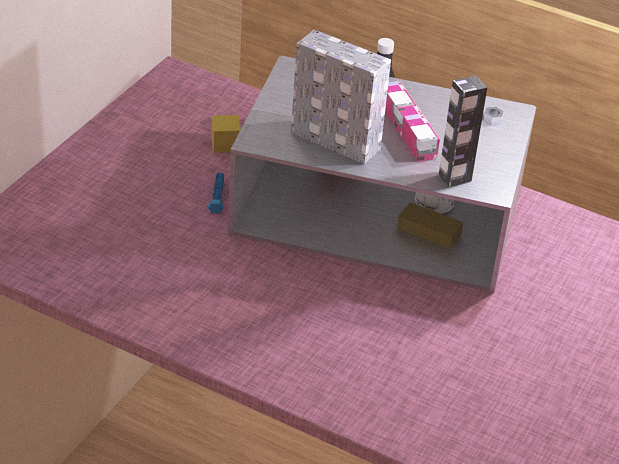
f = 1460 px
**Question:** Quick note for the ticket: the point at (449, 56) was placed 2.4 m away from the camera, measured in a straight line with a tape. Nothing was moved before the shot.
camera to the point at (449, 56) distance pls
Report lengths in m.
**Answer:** 2.4

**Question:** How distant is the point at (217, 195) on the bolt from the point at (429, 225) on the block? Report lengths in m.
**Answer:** 0.3

